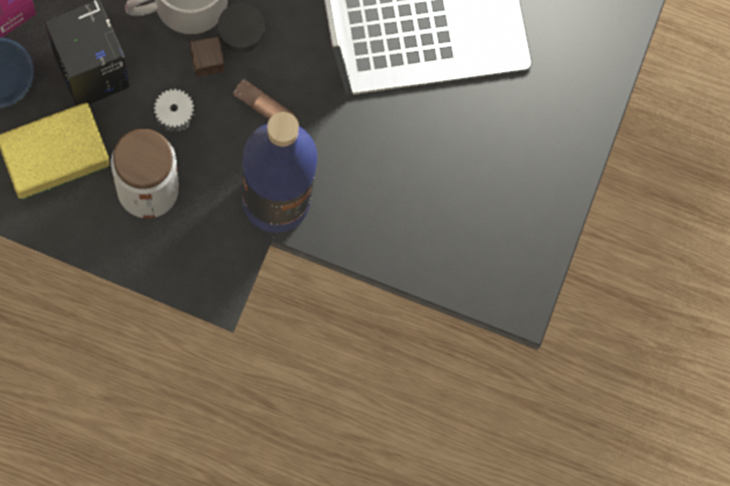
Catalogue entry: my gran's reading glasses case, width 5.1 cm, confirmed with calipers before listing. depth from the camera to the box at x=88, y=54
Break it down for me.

Actual size ≈ 6.9 cm
Edges: (58, 66), (117, 41)
Apparent size = sqrt((117 - 58)^2 + (66 - 41)^2) = 64 px
Focal length ≈ 2010 px
Depth = focal length * actual size / apparent size = 2010 * 6.9 / 64 = 216.7 cm
